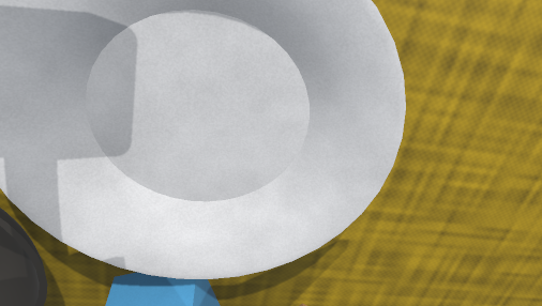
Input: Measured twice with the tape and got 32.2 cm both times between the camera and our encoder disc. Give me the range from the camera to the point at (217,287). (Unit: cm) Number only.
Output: 21.5
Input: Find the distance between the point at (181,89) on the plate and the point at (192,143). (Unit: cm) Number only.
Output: 2.3
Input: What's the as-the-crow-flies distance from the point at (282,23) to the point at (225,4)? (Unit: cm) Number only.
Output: 1.8
